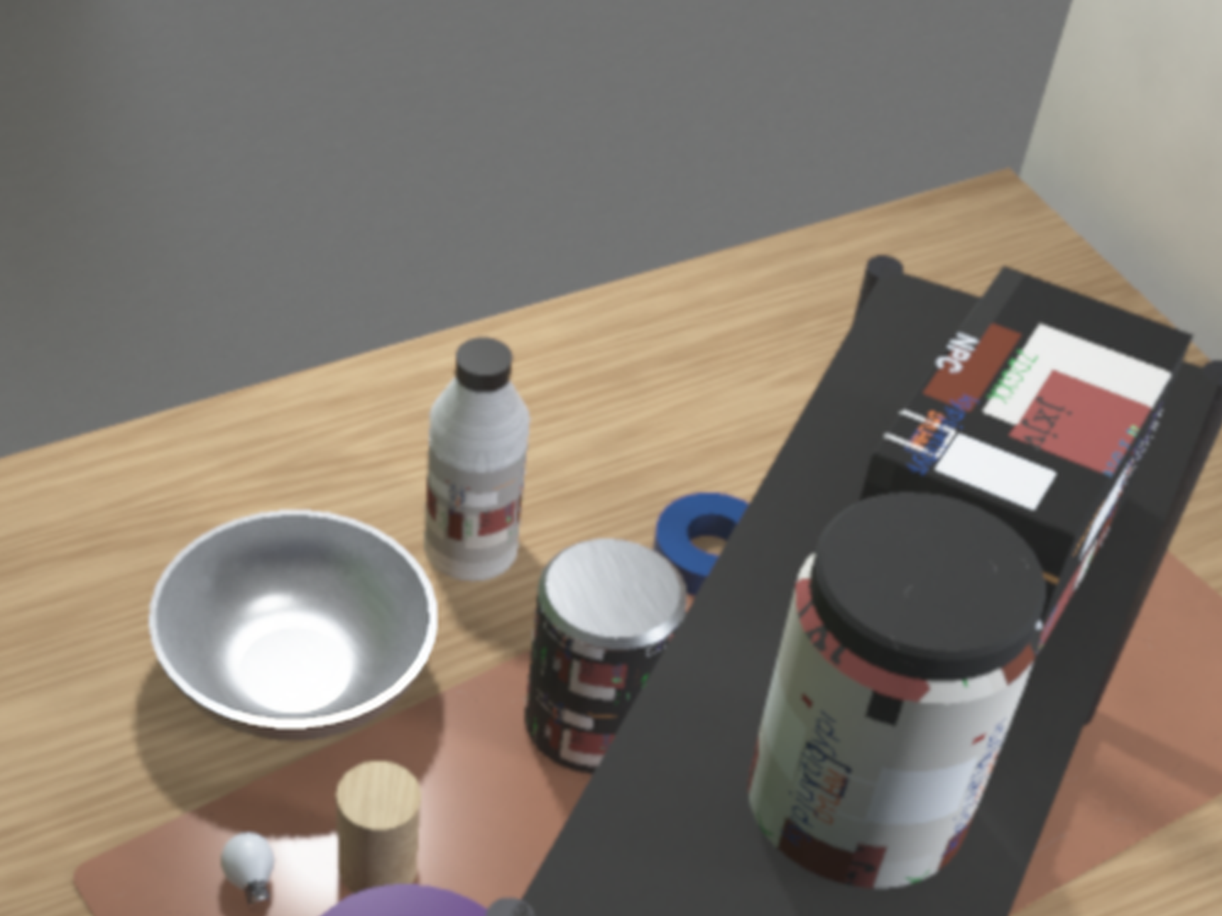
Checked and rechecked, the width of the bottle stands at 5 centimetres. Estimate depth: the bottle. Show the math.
Physical size ≈ 5.0 cm (given)
Opposite edges: (430, 456), (525, 461)
Apparent size = √((525 − 430)² + (461 − 456)²) = 95 px
Focal length ≈ 2090 px
Distance from the camera = focal length × physical size ÷ apparent size = 2090 × 5.0 ÷ 95 = 110.0 cm
